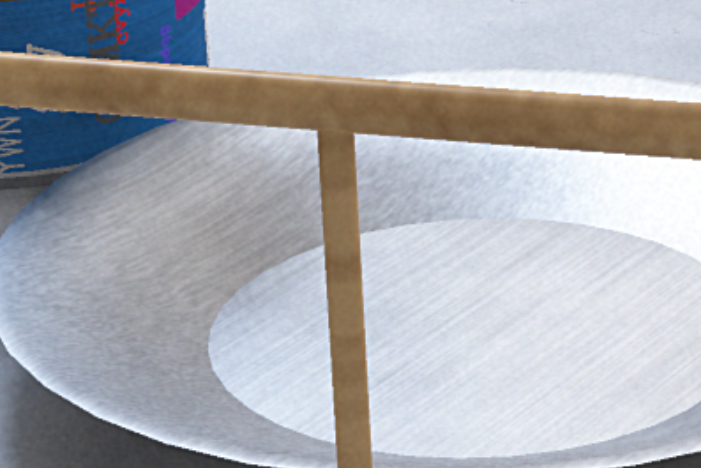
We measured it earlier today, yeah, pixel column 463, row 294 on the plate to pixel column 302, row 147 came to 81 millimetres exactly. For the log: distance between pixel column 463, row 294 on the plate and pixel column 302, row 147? 81 millimetres.
